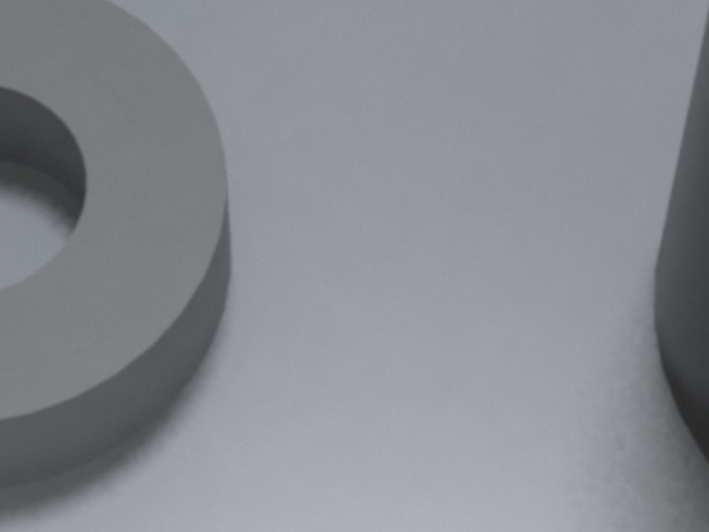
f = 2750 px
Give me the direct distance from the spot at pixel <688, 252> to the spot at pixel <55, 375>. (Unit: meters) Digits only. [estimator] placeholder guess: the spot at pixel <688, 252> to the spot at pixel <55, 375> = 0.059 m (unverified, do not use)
0.078
